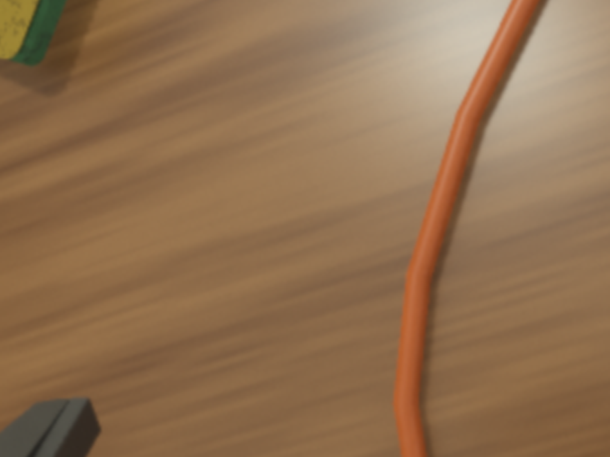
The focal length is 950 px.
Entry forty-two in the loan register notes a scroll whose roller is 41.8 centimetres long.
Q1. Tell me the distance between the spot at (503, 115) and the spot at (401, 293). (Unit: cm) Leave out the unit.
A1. 3.9

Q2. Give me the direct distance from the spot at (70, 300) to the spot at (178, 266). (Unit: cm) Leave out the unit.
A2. 2.7

